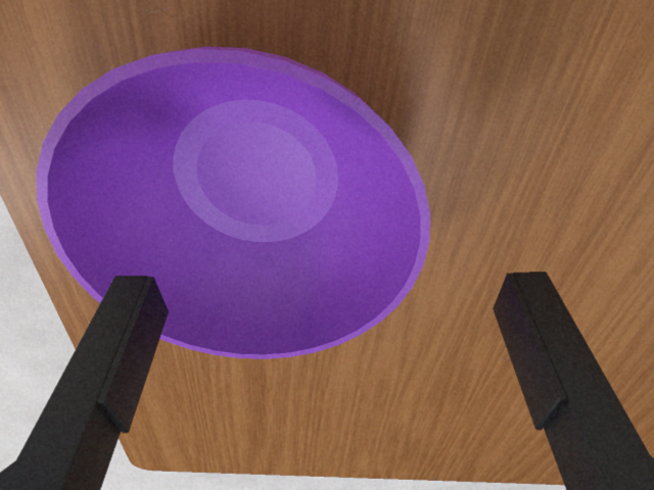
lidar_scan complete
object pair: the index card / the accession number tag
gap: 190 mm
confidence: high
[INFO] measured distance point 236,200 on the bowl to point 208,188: 12 mm.
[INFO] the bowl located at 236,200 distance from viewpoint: 181 mm.
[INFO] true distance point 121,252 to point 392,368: 173 mm.
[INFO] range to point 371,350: 255 mm.
